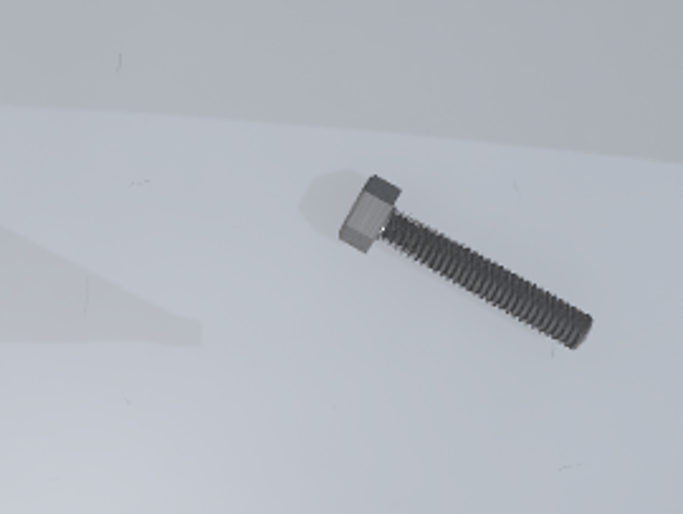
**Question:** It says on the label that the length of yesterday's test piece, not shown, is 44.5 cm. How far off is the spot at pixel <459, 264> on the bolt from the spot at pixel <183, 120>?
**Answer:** 9.4 cm

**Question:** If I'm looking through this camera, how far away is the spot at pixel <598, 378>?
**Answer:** 23 cm

